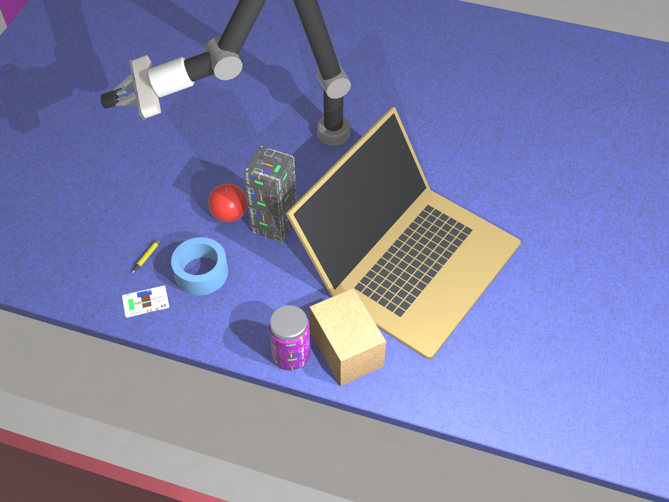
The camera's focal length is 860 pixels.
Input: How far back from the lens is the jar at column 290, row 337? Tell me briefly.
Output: 1.51 m.
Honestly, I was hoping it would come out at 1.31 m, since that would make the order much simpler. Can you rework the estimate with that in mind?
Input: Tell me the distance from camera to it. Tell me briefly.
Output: It's 1.51 m away.
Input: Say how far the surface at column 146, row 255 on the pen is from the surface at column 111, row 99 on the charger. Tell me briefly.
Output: It comes to 0.32 m.
